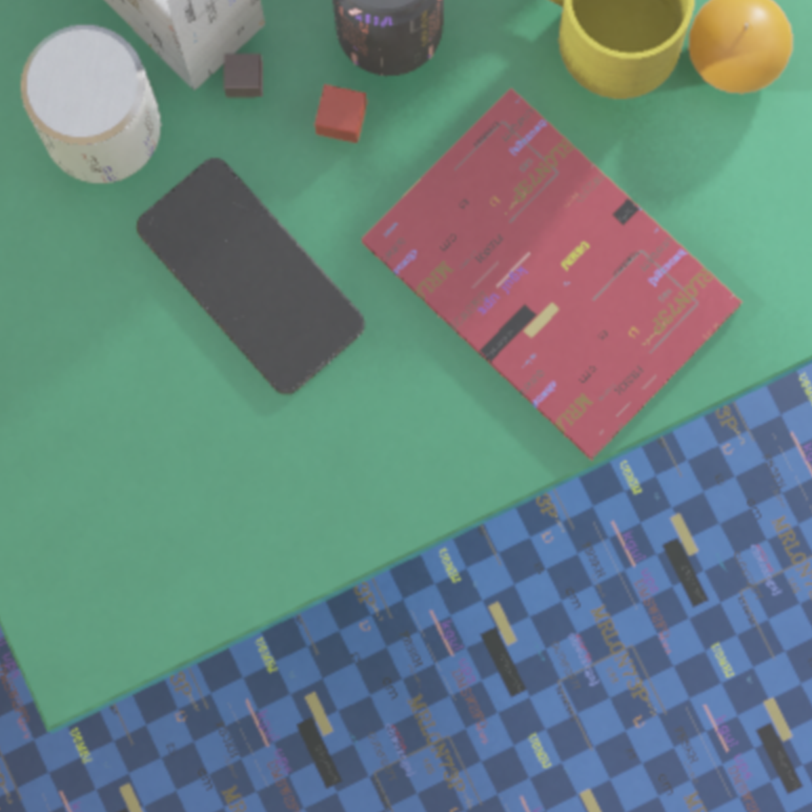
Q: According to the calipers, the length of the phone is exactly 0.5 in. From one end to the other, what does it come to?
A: I think there's been a mix-up: it looks like 0.5 feet, not 0.5 in.
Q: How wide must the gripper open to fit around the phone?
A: 0.2 feet
